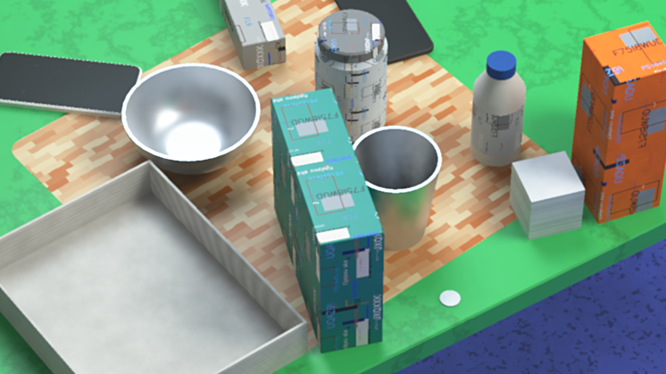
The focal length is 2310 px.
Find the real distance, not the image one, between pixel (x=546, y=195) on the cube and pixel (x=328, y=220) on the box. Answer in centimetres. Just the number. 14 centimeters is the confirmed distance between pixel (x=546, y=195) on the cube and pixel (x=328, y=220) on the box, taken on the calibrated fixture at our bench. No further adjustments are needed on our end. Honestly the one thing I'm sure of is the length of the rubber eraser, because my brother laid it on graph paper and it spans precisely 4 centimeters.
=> 14
